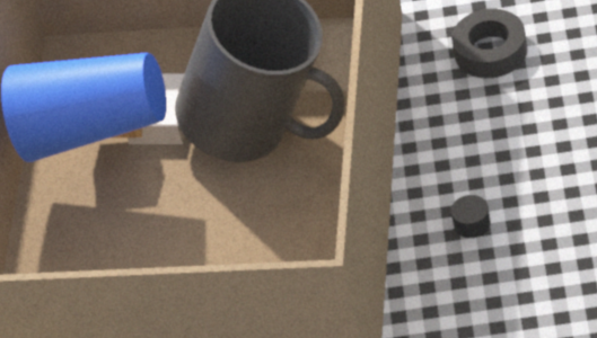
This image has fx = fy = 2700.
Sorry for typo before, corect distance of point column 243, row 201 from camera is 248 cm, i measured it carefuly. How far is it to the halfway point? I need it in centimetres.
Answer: 124 cm.
